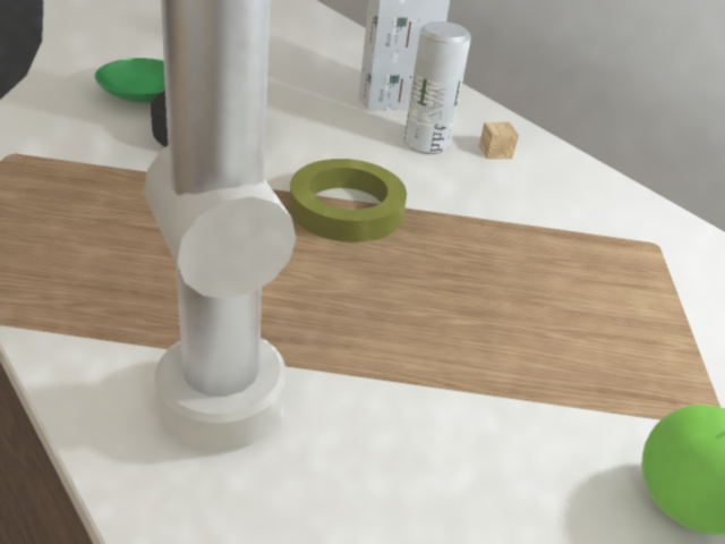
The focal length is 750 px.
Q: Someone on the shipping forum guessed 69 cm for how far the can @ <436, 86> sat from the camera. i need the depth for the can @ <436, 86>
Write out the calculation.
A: Actual size ≈ 5.1 cm
Opposite edges: (412, 83), (459, 92)
Size in pixels = √((459 − 412)² + (92 − 83)²) = 48 px
Distance from the camera = focal length × actual size ÷ size in pixels = 750 × 5.1 ÷ 48 = 79.7 cm
